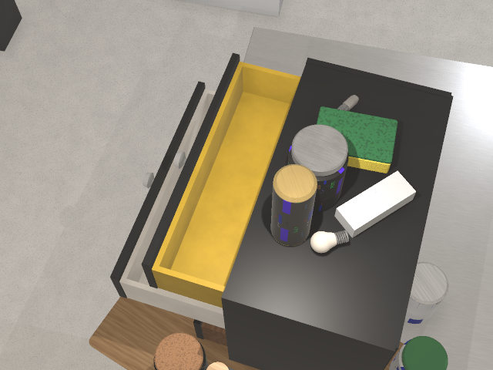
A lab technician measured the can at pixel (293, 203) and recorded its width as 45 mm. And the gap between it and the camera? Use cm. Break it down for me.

True size = 4.5 cm (as stated)
Endpoints: (271, 203), (313, 206)
Size in the image = sqrt((313 - 271)**2 + (206 - 203)**2) = 42 px
Focal length ~ 670 px
Depth = focal length * true size / size in the image = 670 * 4.5 / 42 = 71.8 cm
